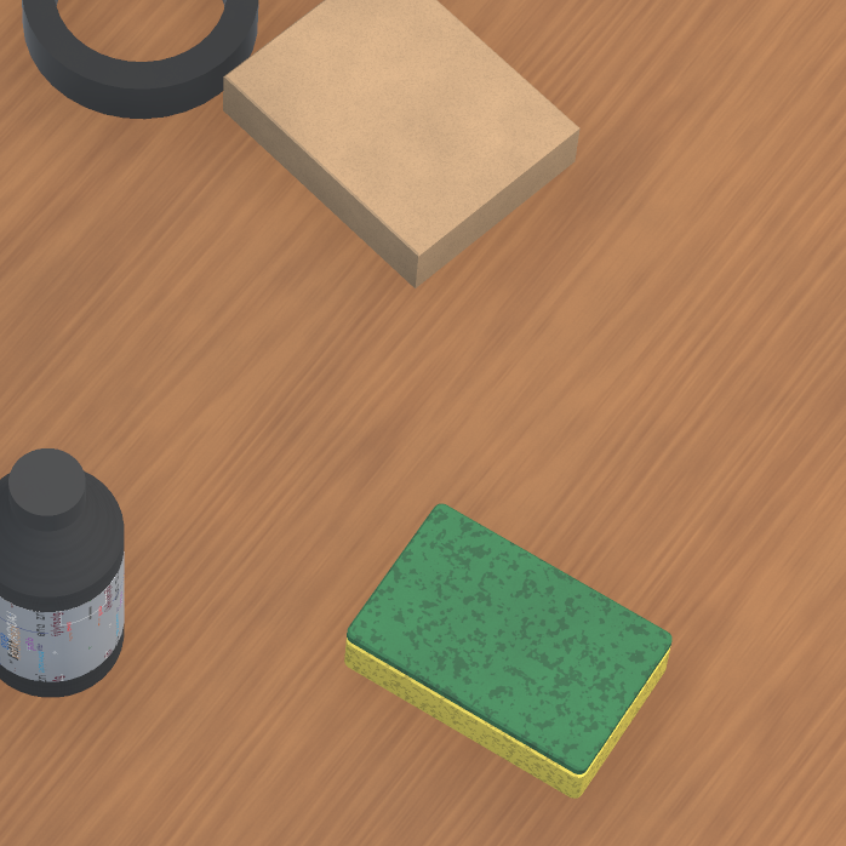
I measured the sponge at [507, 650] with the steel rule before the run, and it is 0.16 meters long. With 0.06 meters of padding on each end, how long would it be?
0.28 meters
